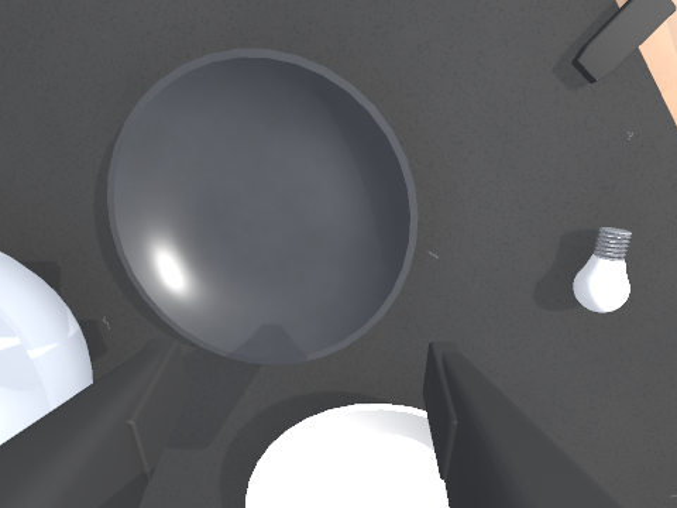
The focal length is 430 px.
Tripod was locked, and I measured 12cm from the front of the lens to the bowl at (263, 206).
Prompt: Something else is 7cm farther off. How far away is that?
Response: 19cm.

